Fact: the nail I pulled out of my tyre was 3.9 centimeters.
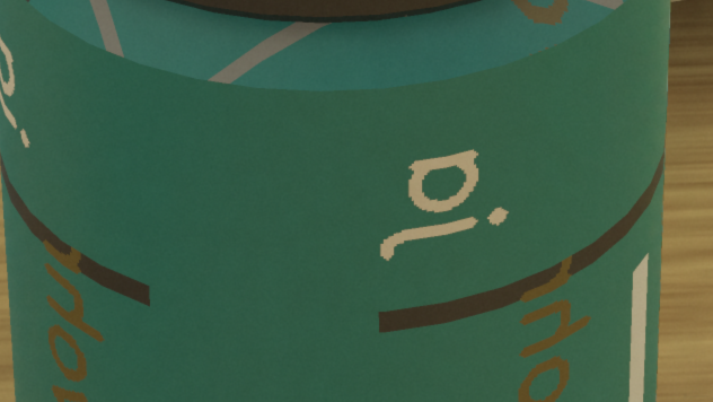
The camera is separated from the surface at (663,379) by 57.7 centimeters.
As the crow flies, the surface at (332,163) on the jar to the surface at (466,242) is 1.9 centimeters.
